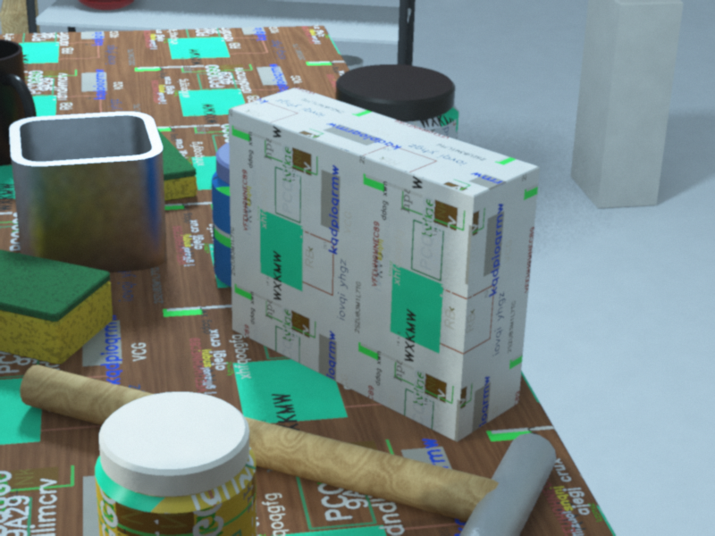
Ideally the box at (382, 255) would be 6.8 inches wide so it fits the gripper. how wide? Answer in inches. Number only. 8
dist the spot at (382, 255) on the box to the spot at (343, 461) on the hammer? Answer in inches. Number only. 5
